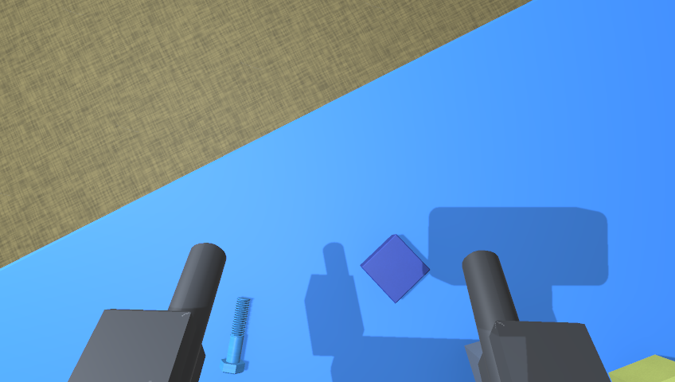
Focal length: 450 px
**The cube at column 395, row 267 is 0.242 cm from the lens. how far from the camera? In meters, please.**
0.242 cm can't be right. It looks like about 0.242 m.

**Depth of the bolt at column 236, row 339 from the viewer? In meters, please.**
Around 0.255 m.

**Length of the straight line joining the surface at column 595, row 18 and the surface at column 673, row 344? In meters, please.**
Around 0.203 m.

